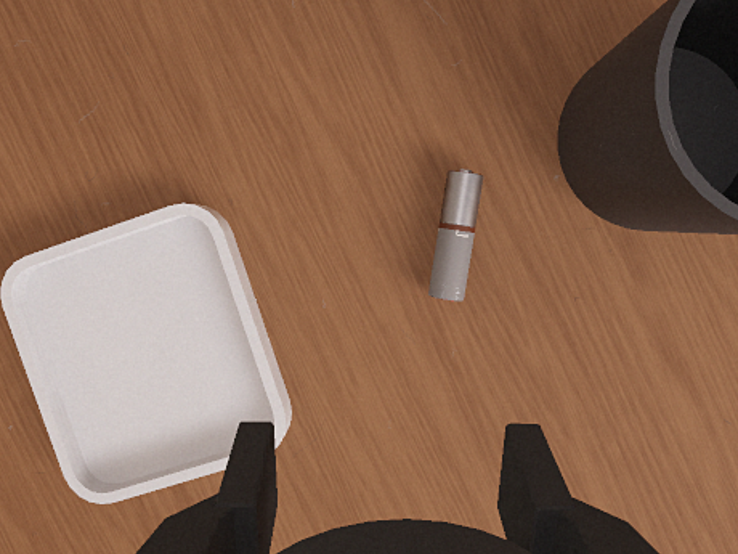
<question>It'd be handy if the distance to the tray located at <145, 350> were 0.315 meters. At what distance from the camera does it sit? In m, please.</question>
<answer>0.276</answer>
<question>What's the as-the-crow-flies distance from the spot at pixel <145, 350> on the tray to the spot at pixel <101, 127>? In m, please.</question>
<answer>0.096</answer>
